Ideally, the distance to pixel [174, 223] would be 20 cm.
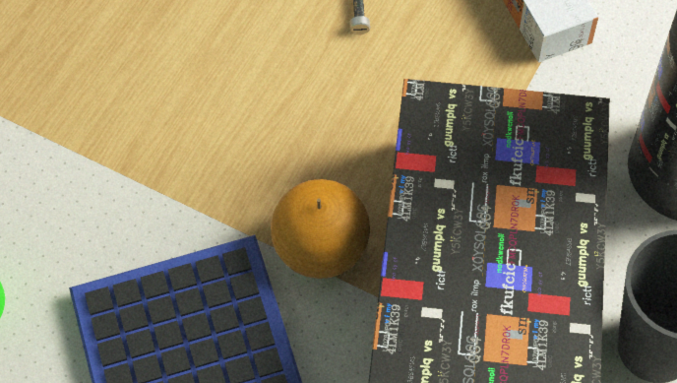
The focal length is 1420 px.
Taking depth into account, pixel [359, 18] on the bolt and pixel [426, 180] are 19.3 cm apart.
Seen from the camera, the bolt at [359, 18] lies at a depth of 105.5 cm.
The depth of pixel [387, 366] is 85.1 cm.
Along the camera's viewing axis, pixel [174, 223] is 99.3 cm out.
